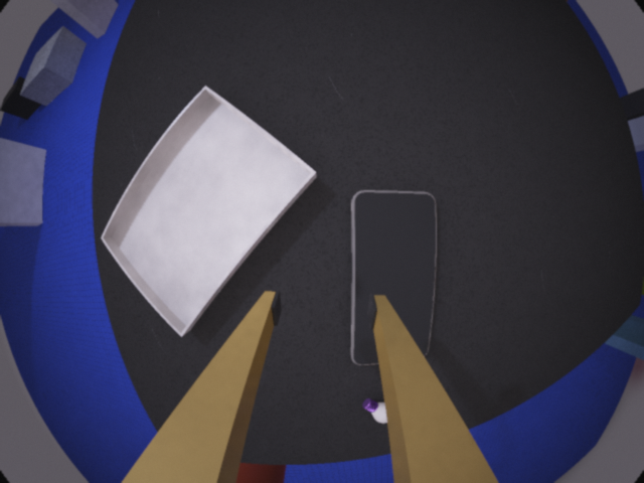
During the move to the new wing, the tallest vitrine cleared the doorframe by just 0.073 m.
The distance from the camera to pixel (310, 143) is 0.206 m.
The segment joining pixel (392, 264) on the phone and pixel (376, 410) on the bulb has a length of 0.149 m.
